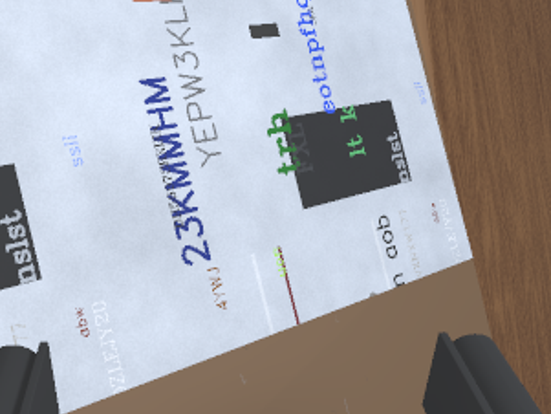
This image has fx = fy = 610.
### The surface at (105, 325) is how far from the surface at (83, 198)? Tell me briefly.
1.7 in or so.

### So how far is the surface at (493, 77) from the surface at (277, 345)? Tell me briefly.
Looks like 49.2 in.

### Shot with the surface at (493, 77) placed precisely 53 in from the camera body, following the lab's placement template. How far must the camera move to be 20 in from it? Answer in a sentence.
It works out to 33 in.

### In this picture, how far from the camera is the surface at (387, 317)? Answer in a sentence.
The depth is 10.5 in.

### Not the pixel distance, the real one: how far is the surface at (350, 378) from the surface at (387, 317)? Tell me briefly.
Straight line: 1.2 in.

